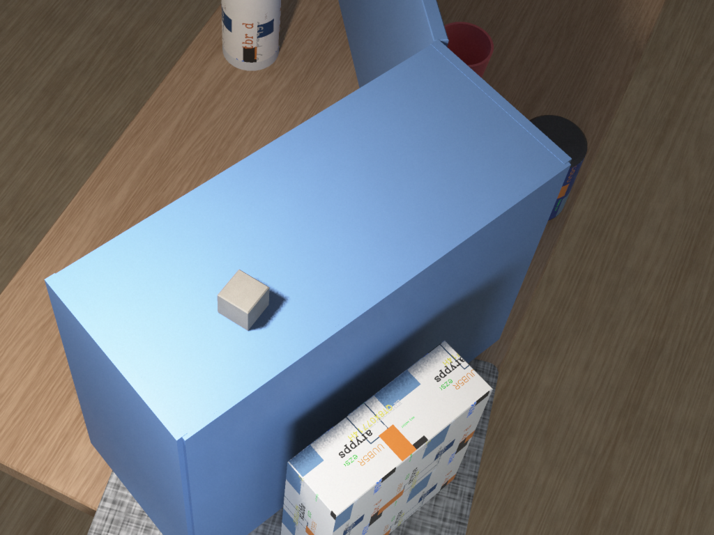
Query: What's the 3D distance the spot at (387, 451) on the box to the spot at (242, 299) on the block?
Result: 19 cm
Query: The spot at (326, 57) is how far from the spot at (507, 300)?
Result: 44 cm
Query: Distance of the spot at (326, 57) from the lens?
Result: 141 cm
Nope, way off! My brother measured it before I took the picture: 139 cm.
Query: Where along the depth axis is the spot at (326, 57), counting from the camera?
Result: 139 cm
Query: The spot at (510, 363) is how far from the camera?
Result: 223 cm
